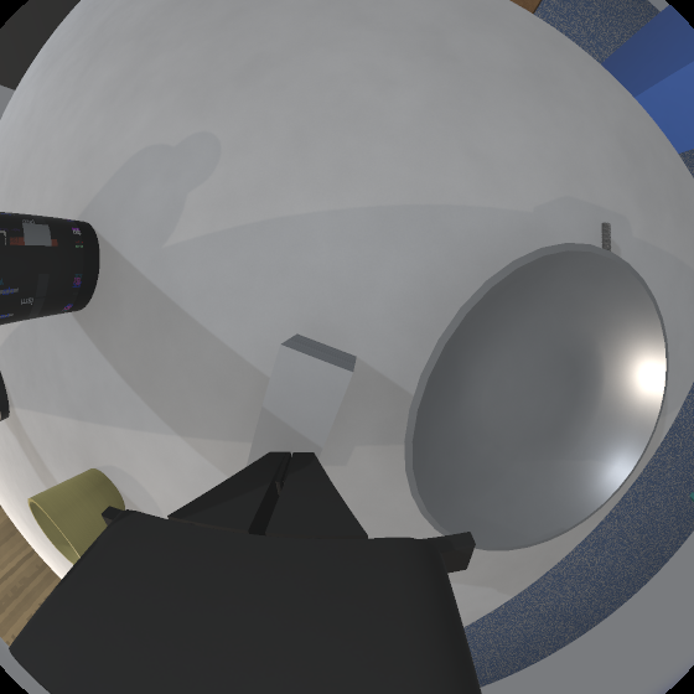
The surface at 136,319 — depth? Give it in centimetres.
14.6 cm.
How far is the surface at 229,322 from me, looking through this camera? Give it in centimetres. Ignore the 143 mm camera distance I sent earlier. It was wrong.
14.2 cm.
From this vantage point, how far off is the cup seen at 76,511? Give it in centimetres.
12.8 cm.
